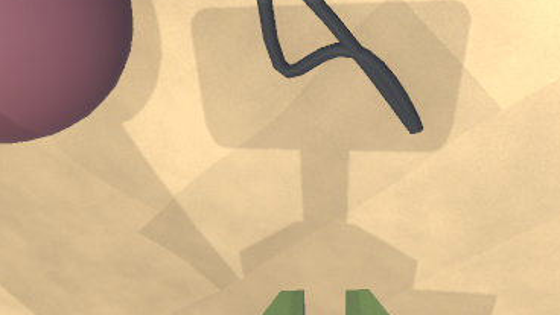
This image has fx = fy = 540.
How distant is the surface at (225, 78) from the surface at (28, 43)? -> 7 centimetres
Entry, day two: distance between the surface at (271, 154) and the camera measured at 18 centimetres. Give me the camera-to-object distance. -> 18 centimetres
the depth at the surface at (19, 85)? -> 11.3 centimetres
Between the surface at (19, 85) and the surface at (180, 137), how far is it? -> 7.6 centimetres
